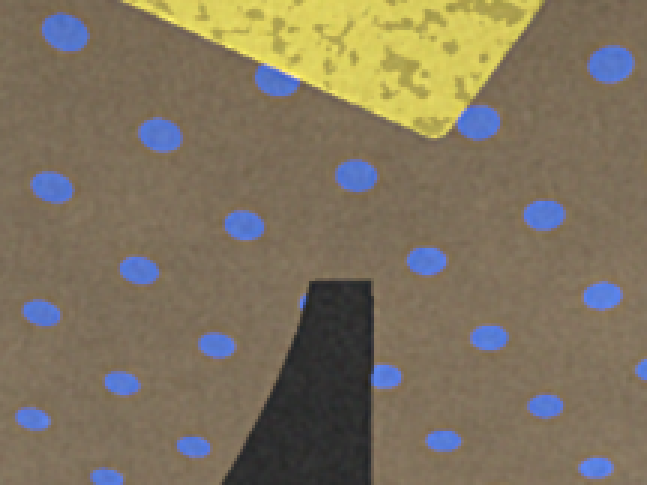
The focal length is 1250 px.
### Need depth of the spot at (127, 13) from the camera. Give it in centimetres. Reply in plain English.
The camera is separated from the spot at (127, 13) by 24.2 cm.

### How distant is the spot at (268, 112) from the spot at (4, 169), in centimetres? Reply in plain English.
The Euclidean distance from the spot at (4, 169) to the spot at (268, 112) measures 6 cm.

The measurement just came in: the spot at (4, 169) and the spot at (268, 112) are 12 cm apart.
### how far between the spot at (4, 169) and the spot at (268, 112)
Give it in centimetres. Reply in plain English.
The straight-line distance between the spot at (4, 169) and the spot at (268, 112) is 12 cm.

